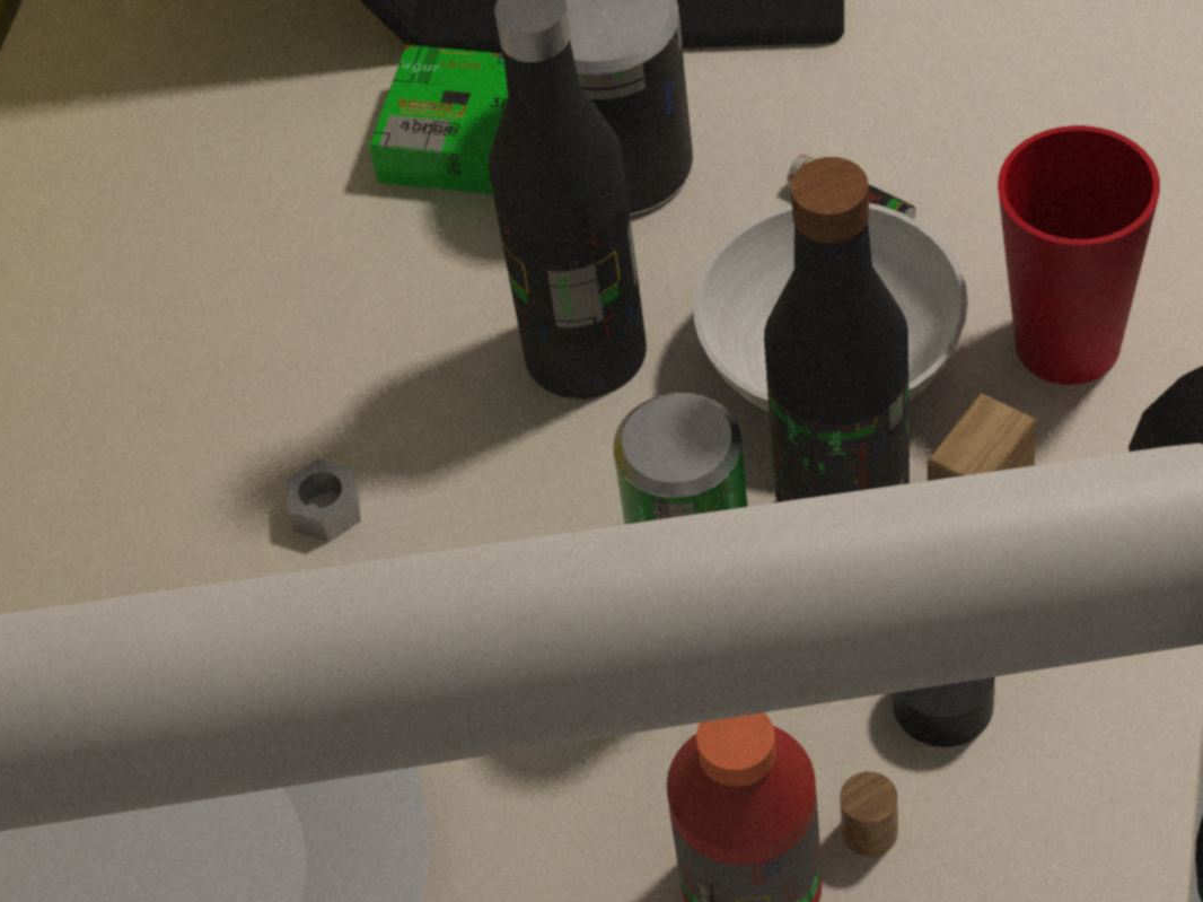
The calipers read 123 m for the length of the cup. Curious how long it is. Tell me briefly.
It looks closer to 123 mm, so I'd double-check that 123 m.

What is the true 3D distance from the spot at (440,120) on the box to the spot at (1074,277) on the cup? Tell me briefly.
Around 351 mm, point to point.

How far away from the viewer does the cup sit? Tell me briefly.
It's 1198 mm away.

